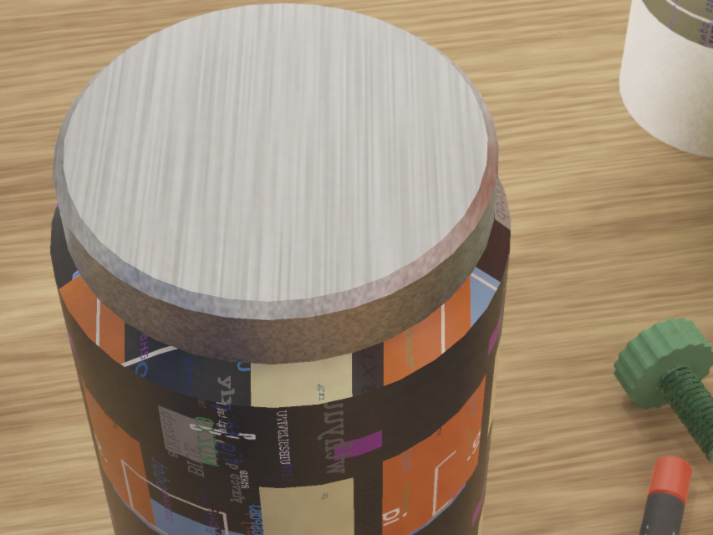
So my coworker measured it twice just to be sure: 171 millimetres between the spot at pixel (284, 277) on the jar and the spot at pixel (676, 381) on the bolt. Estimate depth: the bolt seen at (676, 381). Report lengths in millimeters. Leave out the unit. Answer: 380
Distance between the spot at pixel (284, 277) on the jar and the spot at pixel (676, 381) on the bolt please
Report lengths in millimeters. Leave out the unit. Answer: 171
